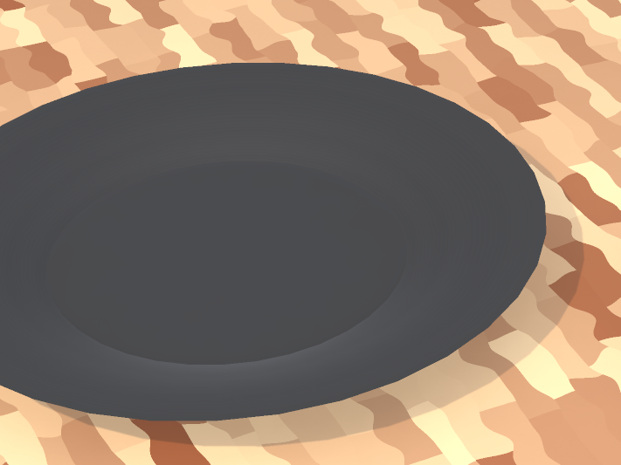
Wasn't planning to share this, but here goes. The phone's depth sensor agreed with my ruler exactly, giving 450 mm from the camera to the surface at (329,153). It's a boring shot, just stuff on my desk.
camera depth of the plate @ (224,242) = 425 mm
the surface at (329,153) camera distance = 450 mm
